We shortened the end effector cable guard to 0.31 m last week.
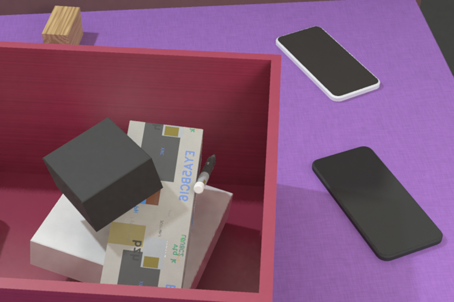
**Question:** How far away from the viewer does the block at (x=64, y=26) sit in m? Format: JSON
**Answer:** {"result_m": 1.078}

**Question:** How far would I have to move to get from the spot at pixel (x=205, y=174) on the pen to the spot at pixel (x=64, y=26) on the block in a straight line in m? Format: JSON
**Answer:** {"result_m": 0.404}

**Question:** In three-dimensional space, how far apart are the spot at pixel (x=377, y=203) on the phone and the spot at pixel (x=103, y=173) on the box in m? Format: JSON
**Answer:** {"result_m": 0.317}

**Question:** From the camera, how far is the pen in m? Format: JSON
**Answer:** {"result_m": 0.766}

